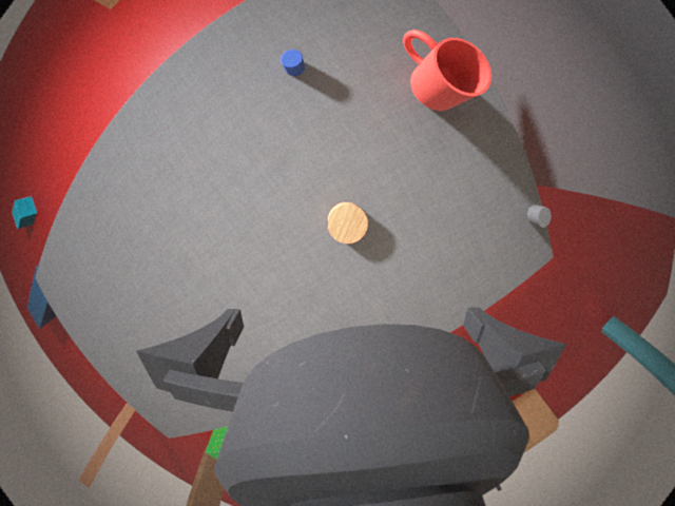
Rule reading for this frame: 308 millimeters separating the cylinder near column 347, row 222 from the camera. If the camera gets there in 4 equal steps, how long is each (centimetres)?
7.7
